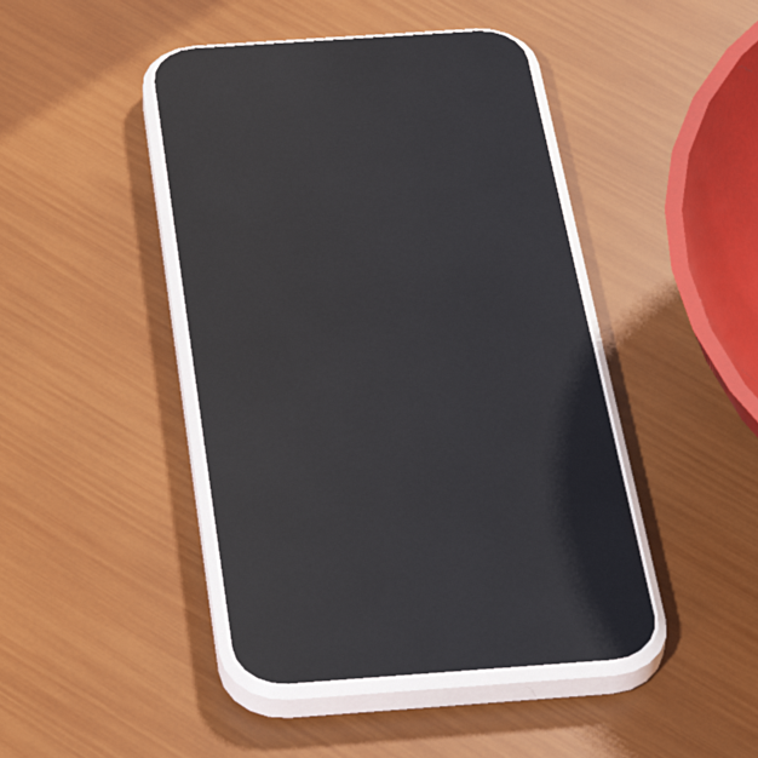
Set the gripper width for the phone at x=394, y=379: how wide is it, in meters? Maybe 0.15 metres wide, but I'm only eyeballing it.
0.076 metres

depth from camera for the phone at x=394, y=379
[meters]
0.718 metres

